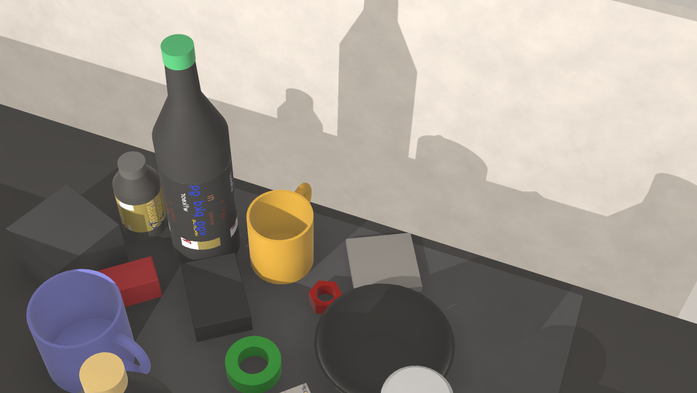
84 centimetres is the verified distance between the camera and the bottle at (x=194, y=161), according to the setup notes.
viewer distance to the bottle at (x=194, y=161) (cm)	84
